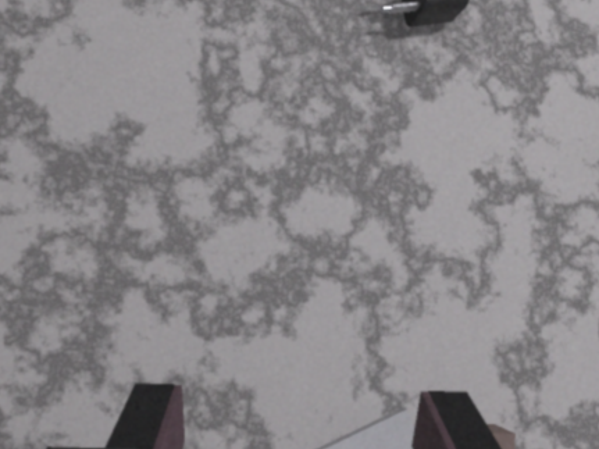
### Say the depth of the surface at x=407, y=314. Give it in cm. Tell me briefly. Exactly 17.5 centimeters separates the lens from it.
The depth is 17.5 centimetres.

